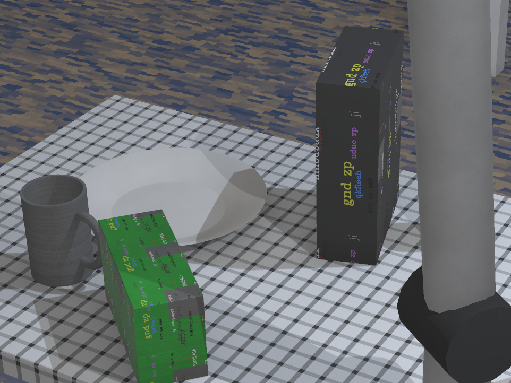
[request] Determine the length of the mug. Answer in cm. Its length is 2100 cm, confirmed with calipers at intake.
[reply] Roughly 12 cm. The 2100 cm figure must have the wrong number or unit.
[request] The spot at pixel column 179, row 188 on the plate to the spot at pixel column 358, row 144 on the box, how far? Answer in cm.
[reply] 30 cm
